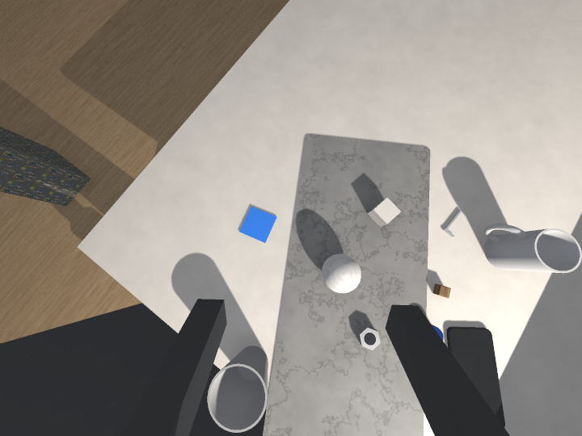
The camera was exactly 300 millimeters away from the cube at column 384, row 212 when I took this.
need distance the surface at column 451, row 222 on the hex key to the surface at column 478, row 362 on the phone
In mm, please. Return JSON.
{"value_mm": 190}
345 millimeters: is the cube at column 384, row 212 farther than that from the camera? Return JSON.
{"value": false}
